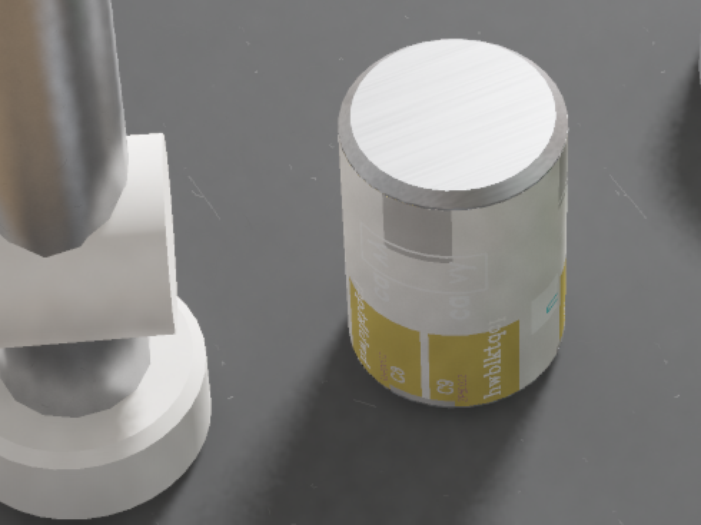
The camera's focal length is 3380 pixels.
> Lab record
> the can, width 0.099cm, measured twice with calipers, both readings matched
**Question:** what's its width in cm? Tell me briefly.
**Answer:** It looks closer to 7.2cm, so I'd double-check that 0.099cm.

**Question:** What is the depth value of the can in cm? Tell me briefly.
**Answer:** The camera is 106.8cm from the can.

